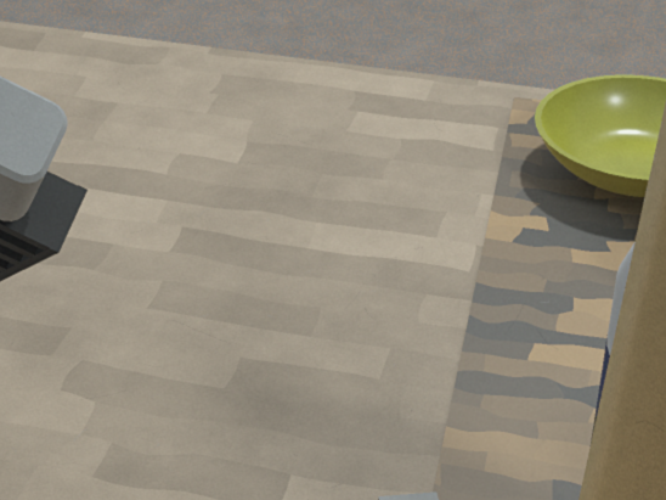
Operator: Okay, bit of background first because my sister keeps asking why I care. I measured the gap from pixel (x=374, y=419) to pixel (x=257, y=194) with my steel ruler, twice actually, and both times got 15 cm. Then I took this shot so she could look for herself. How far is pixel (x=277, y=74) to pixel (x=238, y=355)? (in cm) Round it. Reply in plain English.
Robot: A straight line from pixel (x=277, y=74) to pixel (x=238, y=355) would be 21 cm long.
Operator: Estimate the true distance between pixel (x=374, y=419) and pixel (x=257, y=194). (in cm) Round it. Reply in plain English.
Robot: Straight-line distance, pixel (x=374, y=419) to pixel (x=257, y=194): 15 cm.
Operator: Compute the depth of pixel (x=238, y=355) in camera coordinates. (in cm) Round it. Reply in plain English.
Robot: Measured from the camera, pixel (x=238, y=355) is 60 cm away.
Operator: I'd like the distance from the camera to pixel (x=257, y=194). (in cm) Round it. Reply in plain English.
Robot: The distance between the lens and pixel (x=257, y=194) is 69 cm.
